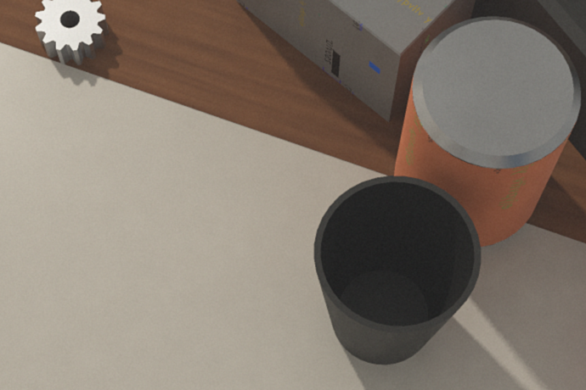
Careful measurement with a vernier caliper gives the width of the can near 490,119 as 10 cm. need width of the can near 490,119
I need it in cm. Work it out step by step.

Actual size = 10.0 cm (as stated)
Answer: 10.0 cm
